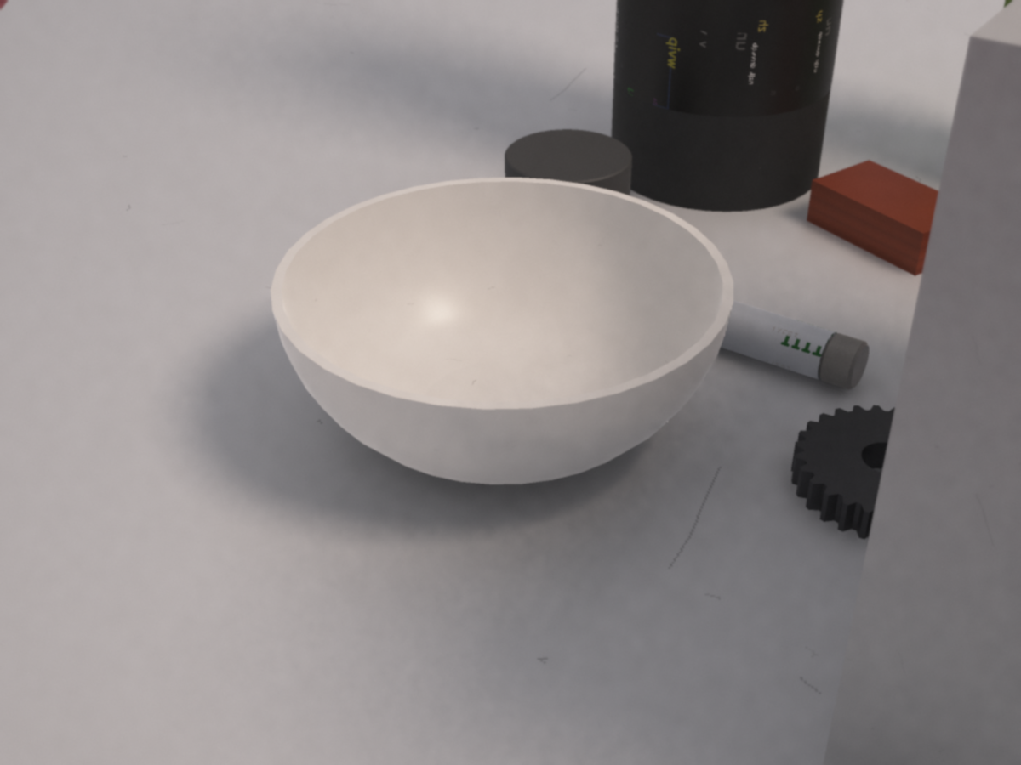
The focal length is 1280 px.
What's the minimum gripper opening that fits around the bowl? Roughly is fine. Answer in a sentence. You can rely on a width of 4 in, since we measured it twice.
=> That's given as 4 in.
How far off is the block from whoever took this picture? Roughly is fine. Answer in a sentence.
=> That's 16 in.
